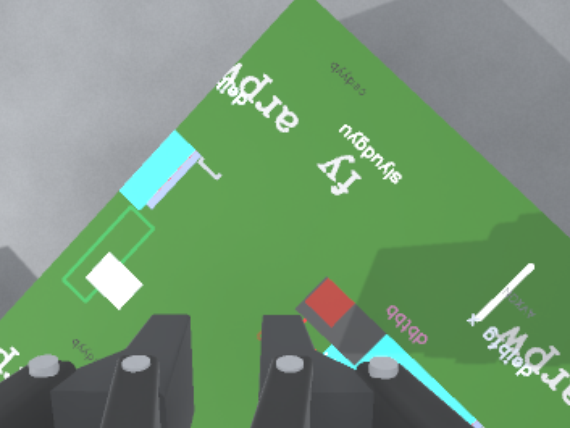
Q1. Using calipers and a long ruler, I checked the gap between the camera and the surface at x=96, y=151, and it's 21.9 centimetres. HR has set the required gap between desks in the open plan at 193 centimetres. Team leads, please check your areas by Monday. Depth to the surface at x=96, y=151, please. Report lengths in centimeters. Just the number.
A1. 21.9

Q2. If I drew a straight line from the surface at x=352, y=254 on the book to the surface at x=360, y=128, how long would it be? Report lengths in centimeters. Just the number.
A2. 3.8

